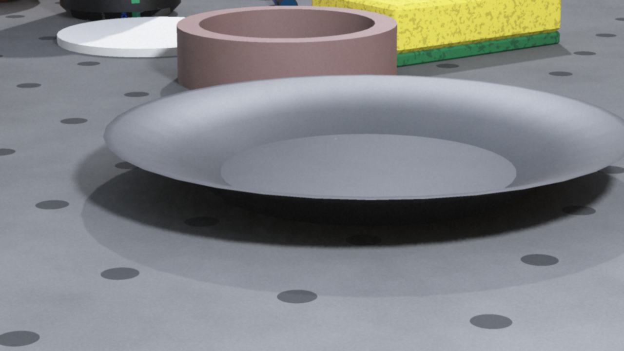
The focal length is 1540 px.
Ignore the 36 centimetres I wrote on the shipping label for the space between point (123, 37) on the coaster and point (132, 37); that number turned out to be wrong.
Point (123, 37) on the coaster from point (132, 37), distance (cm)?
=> 0.5 centimetres
